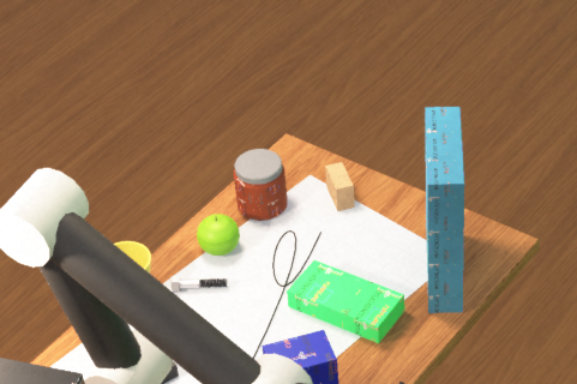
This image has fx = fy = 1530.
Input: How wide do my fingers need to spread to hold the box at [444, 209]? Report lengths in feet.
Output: 0.2 feet
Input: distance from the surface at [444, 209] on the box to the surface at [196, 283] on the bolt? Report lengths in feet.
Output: 1.5 feet
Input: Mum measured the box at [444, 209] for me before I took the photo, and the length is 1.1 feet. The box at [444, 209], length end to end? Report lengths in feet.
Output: 1.1 feet
